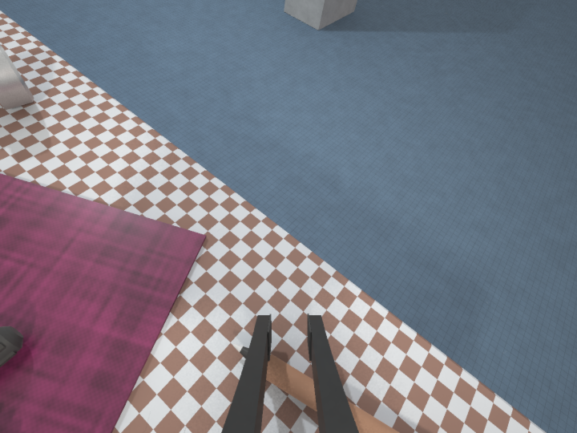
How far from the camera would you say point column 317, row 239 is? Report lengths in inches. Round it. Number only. 42
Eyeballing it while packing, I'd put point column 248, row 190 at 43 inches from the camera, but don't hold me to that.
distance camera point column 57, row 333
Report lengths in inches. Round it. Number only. 6
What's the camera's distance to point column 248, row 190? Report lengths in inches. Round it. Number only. 45
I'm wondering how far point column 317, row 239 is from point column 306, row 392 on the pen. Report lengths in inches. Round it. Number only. 37
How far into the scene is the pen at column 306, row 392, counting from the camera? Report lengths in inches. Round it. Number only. 5
